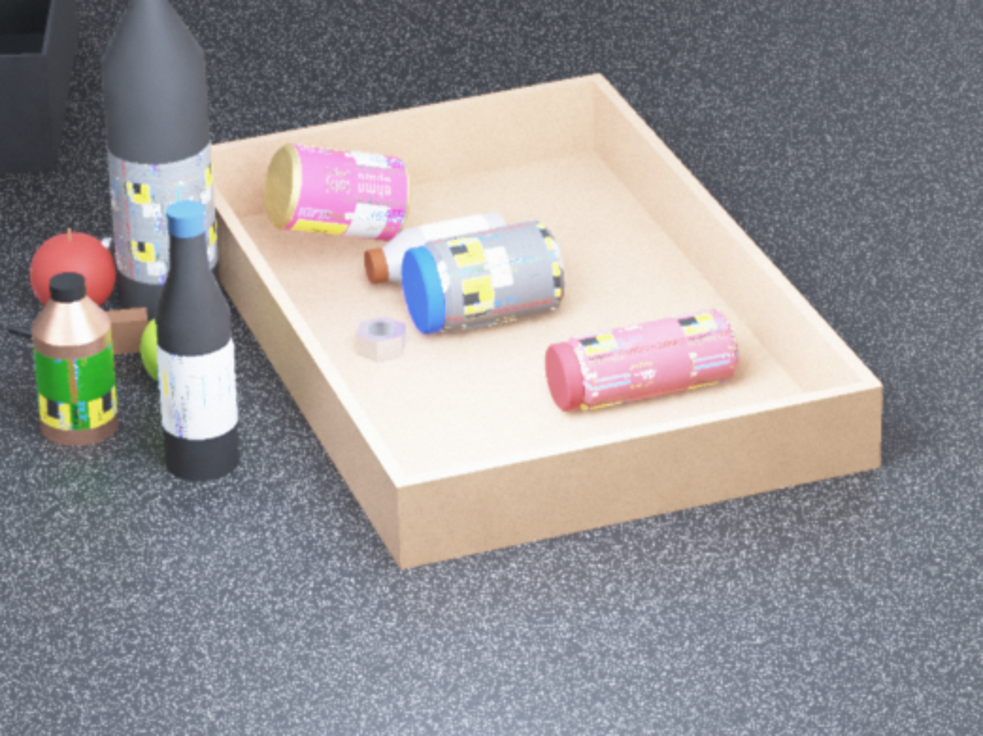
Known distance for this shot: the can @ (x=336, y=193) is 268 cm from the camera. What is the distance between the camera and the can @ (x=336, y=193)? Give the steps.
Distance = 268.0 cm, as given
There's nothing to calculate: the depth is 268.0 cm.
